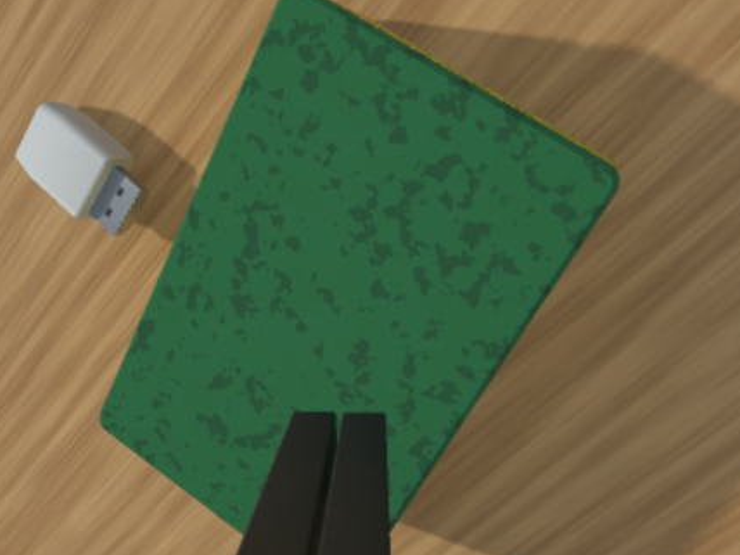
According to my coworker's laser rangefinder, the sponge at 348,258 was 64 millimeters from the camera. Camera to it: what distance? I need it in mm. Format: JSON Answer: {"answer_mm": 64}
